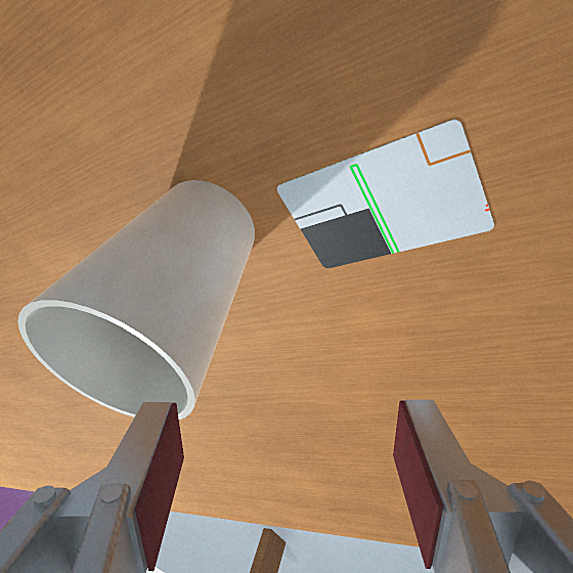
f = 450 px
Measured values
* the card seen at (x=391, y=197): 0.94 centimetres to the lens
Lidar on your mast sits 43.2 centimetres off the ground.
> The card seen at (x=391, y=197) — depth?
About 19.9 centimetres, going by the photo. Is 0.94 centimetres a typo?
